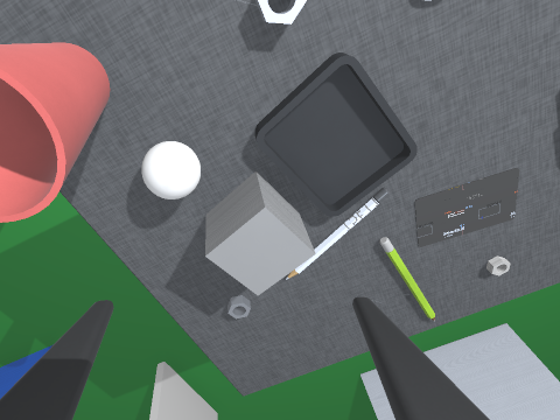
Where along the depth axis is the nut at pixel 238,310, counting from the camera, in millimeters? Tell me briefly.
It's roughly 337mm from the lens.
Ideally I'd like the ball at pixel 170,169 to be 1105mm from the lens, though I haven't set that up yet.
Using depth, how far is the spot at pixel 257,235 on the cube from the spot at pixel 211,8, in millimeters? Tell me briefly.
142mm or so.
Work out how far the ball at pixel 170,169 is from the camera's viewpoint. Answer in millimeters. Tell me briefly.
Approximately 215mm.
